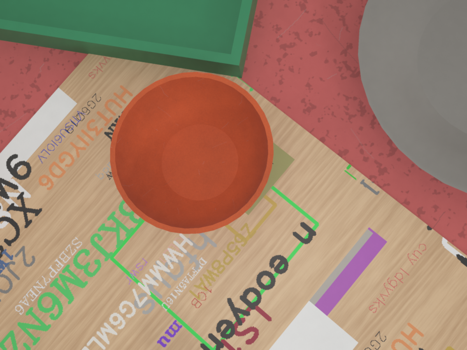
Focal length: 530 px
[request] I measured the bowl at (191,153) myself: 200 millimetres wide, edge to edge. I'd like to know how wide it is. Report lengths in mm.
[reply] 200 millimetres.
